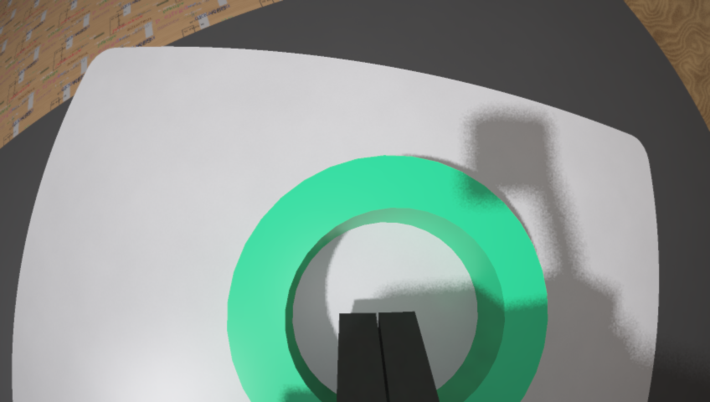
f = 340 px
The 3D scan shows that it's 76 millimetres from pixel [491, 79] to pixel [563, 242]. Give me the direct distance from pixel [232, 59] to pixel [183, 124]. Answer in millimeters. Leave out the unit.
34
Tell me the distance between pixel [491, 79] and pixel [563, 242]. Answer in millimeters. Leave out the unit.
76
